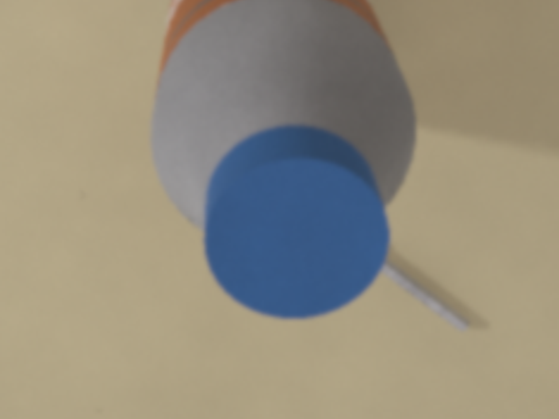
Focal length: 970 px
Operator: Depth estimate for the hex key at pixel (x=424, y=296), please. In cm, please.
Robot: 32
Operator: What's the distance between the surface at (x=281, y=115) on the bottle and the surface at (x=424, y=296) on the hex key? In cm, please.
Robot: 16
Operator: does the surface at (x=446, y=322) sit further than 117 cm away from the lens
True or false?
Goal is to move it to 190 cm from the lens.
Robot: false
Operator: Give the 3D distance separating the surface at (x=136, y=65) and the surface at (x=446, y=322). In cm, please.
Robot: 13
